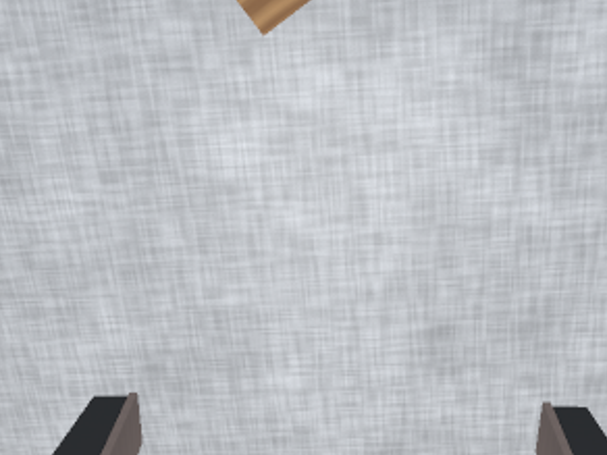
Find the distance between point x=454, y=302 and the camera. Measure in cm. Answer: 47.9 centimetres
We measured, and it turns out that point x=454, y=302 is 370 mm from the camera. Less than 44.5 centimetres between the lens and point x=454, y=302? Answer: yep
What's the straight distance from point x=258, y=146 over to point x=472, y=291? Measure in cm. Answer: 13.4 centimetres
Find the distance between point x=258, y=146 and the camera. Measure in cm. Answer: 34.1 centimetres
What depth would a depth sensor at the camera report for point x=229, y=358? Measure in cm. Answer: 39 centimetres
